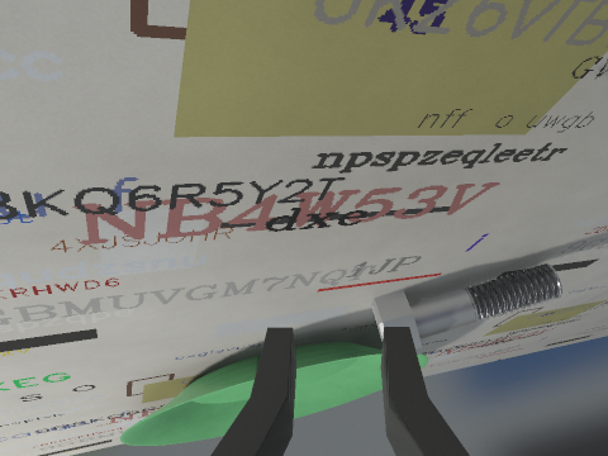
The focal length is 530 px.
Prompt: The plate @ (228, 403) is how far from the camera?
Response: 41.7 cm.

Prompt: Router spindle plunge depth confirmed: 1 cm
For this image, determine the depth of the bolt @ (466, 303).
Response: 26.5 cm.

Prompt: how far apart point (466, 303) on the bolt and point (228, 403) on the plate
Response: 23.1 cm.

